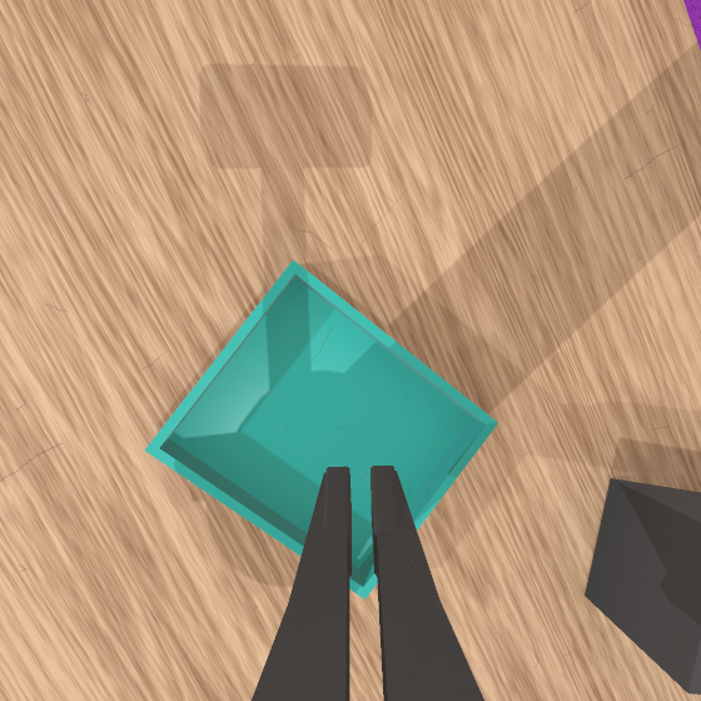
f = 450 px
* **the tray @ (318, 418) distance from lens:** 6.5 inches.
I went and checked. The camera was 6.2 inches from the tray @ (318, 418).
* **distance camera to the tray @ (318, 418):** 6.2 inches.
